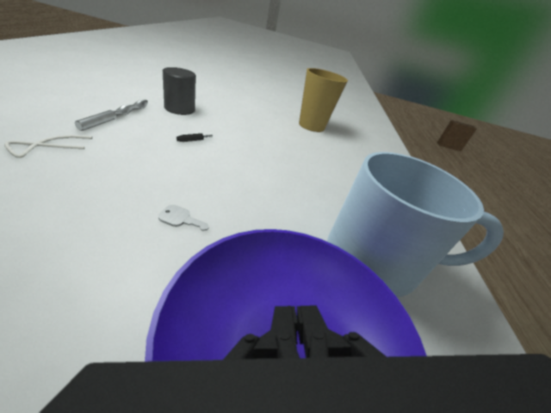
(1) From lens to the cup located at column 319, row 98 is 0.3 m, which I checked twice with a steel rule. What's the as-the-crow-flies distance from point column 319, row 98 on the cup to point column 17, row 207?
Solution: It comes to 0.273 m.
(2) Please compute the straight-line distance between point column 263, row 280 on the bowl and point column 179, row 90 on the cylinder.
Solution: 0.22 m
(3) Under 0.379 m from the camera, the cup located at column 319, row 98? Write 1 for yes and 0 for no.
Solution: 1
